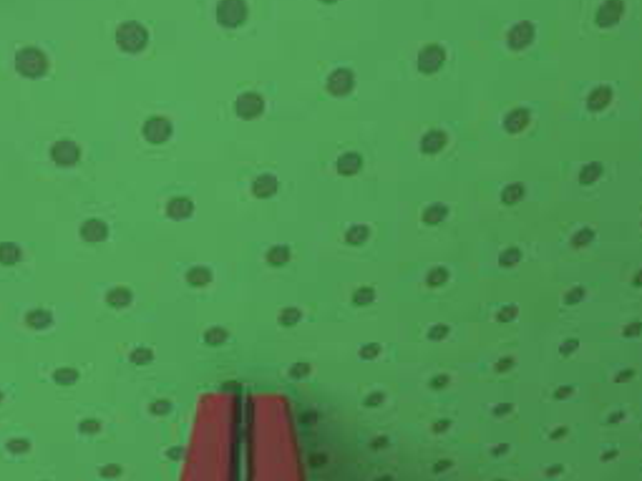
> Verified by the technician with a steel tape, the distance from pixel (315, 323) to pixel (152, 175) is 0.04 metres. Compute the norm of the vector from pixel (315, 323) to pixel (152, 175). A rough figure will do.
I'll go with the given 0.04 metres.
